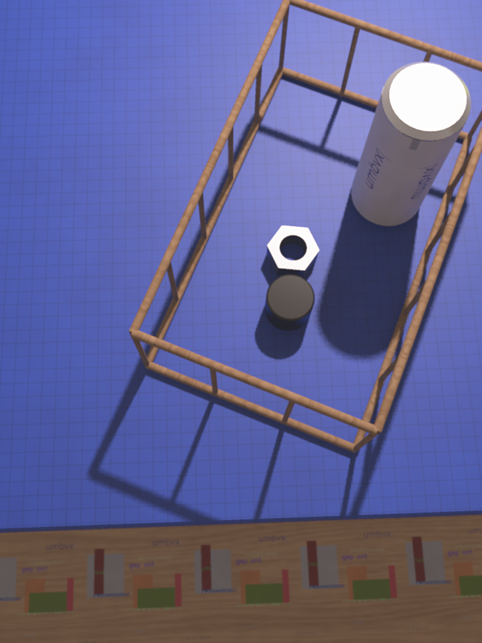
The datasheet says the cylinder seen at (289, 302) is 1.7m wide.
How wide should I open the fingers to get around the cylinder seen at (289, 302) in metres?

I think there's been a mix-up: it looks like 0.033m, not 1.7m.

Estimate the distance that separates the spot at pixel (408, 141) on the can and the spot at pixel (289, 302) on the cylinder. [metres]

The distance is about 0.135m.

